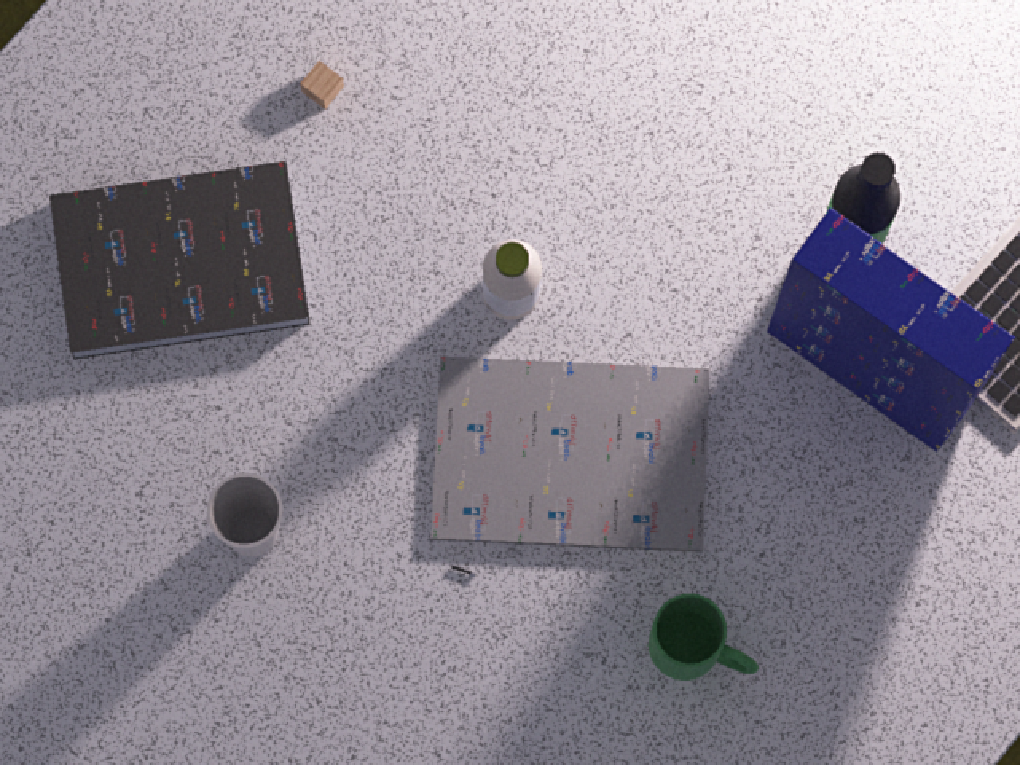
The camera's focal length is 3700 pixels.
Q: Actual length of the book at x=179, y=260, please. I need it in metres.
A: 0.22 meters
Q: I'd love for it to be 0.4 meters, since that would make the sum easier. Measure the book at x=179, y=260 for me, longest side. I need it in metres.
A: 0.22 meters
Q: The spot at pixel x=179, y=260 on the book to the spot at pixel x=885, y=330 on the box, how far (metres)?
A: 0.67 meters
